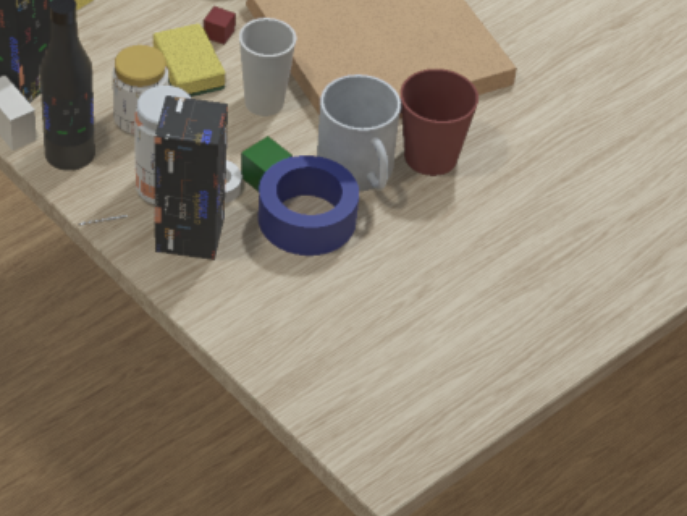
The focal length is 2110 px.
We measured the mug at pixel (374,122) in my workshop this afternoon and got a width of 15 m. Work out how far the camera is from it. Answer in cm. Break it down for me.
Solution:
15 m can't be right, so I'll go by the picture.
True size: about 8.9 cm
Edge pixels: (319, 127), (396, 136)
Apparent size = sqrt((396 - 319)^2 + (136 - 127)^2) = 78 px
Distance from the camera = focal length * true size / apparent size = 2110 * 8.9 / 78 = 240.8 cm
